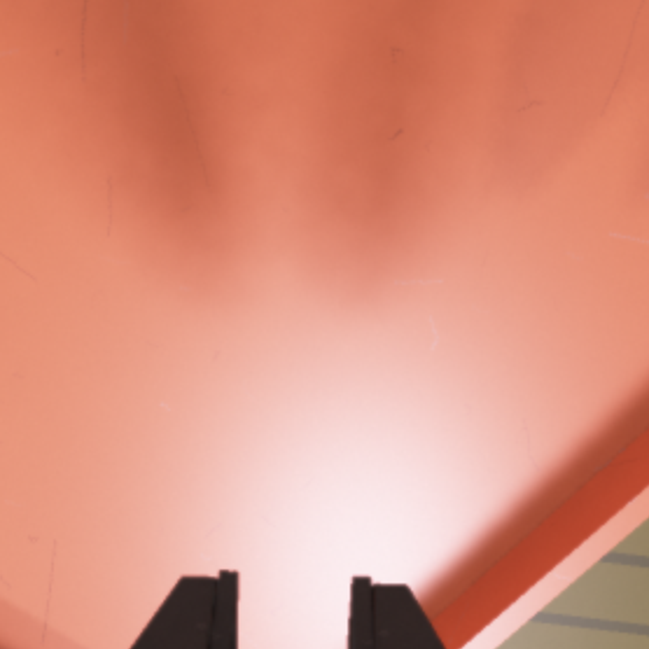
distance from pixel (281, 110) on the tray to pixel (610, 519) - 56 mm
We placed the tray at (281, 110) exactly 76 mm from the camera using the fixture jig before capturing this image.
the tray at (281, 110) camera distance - 76 mm
